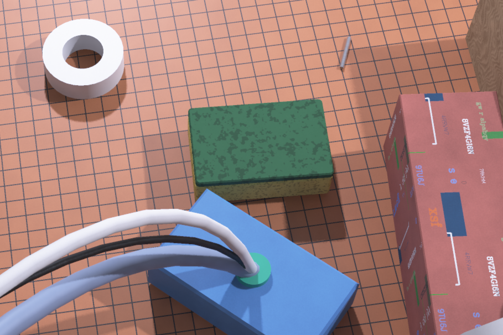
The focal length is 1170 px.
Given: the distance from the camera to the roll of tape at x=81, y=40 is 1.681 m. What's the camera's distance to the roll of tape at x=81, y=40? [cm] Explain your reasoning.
Distance ≈ 168.1 cm (your figure)
Answer: 168.1 cm
